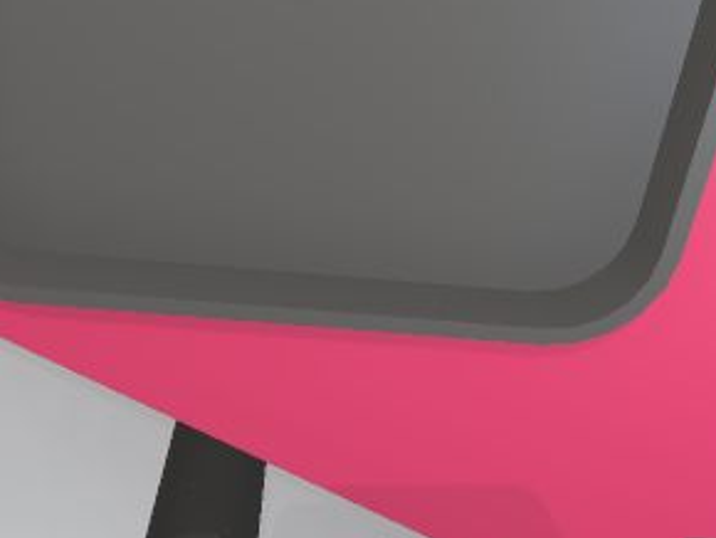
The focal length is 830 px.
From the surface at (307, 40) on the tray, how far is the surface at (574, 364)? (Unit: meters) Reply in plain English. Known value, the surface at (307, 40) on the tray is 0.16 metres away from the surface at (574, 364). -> From what you told me, 0.16 metres.
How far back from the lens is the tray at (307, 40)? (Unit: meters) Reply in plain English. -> Depth: 0.258 metres.
